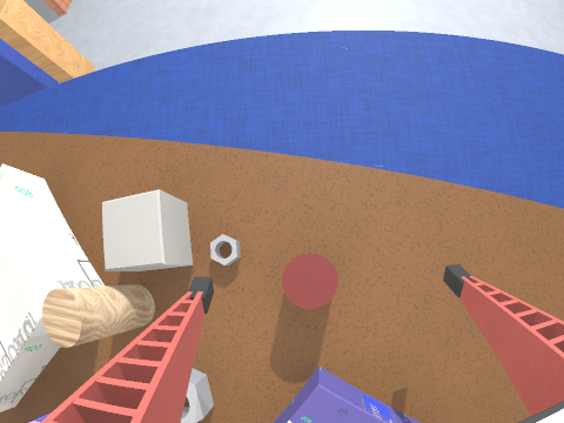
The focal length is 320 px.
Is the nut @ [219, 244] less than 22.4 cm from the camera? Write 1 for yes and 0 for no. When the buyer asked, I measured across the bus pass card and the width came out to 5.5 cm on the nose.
1

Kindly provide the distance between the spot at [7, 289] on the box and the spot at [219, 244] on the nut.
About 15.5 cm

